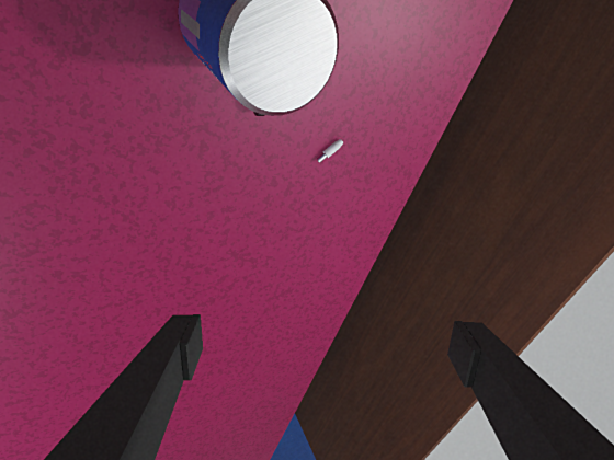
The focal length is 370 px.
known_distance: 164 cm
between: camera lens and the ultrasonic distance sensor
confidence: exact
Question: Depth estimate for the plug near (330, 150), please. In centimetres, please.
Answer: The range from the camera to the plug near (330, 150) is 39.5 centimeters.

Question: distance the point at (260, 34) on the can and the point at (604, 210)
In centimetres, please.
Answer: Taking depth into account, the point at (260, 34) on the can and the point at (604, 210) are 59.1 centimeters apart.

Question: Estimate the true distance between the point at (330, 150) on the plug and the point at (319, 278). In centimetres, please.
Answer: From the point at (330, 150) on the plug to the point at (319, 278) it is 21 centimeters.

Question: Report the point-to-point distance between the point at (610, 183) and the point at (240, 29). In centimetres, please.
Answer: As the crow flies, the point at (610, 183) to the point at (240, 29) is 59.8 centimeters.

